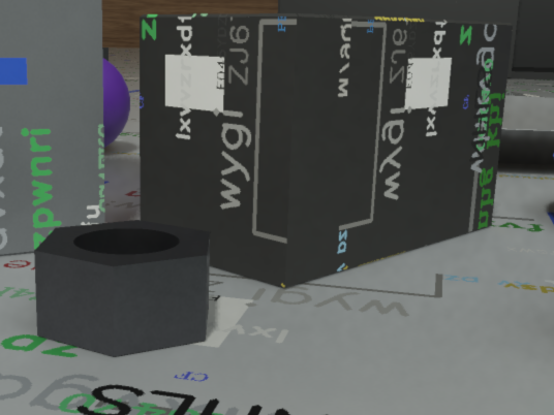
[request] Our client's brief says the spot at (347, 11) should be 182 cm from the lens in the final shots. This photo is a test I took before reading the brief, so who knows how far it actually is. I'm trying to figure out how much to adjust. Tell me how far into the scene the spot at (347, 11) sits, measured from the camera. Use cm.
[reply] 149.8 cm
